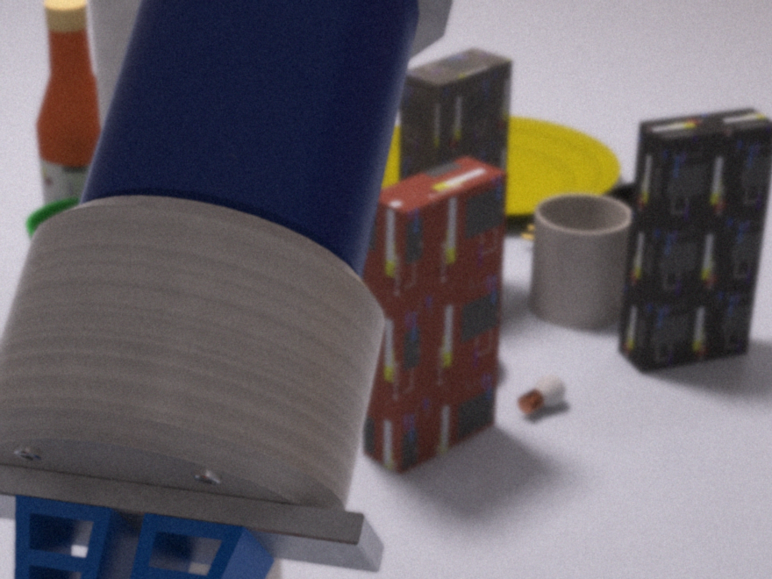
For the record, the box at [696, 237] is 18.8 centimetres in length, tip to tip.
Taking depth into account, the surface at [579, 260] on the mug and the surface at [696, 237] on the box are 10.4 centimetres apart.
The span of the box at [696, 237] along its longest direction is 18.8 centimetres.
